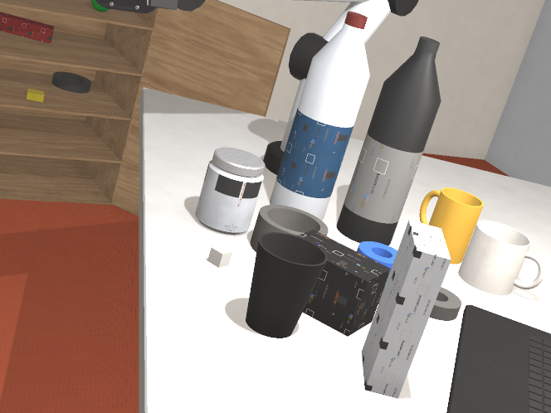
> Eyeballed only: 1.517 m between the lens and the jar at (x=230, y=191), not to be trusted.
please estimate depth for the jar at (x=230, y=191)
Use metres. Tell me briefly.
About 1.385 m from the camera.
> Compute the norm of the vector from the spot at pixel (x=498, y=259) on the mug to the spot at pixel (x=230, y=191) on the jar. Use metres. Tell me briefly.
About 0.404 m.
